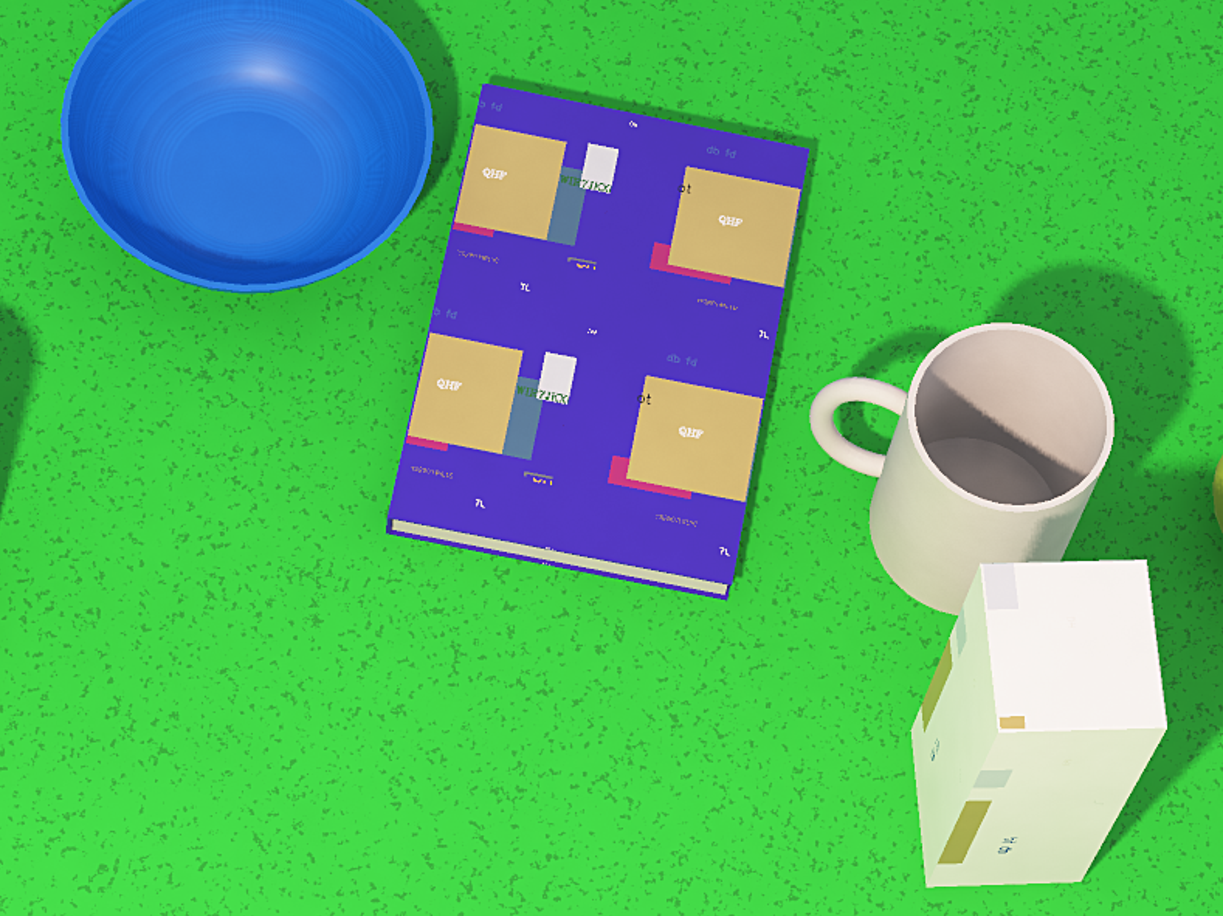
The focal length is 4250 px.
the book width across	15 cm
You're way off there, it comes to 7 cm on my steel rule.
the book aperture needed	7 cm
